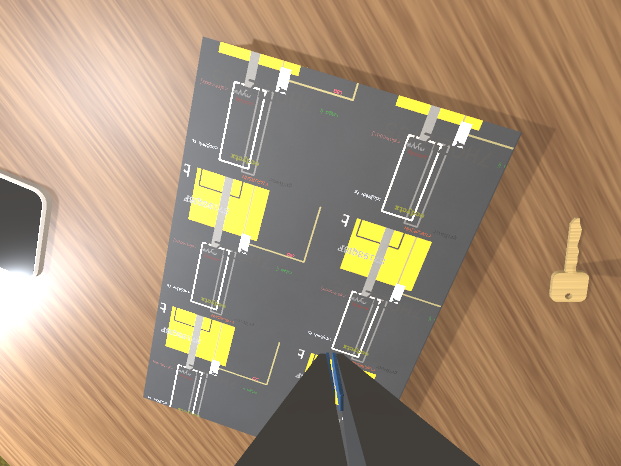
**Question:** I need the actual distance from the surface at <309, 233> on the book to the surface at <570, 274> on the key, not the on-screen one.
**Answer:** 15.3 cm

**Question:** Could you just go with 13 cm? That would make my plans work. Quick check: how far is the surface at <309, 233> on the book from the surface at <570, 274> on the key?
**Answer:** 15.3 cm

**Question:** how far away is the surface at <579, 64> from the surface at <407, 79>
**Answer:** 8.4 cm

